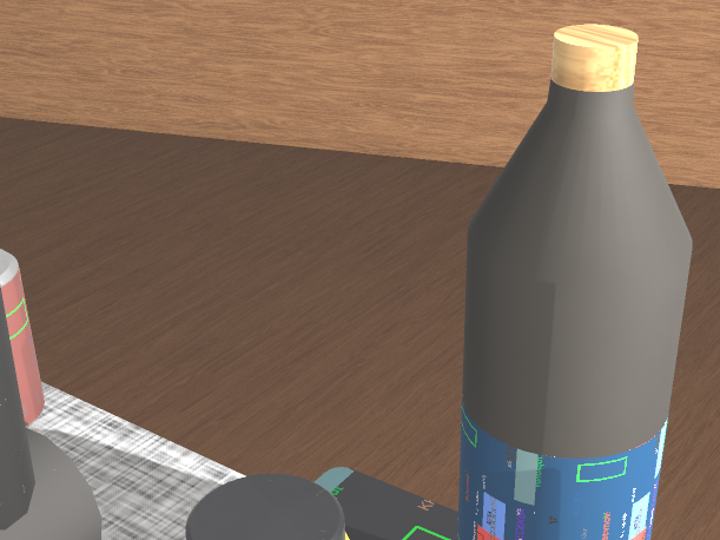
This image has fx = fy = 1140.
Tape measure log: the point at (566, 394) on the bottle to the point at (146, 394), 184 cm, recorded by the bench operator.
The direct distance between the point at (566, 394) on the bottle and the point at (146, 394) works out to 184 cm.
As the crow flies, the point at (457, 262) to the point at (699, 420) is 79 cm.
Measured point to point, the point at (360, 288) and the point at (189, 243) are 49 cm apart.
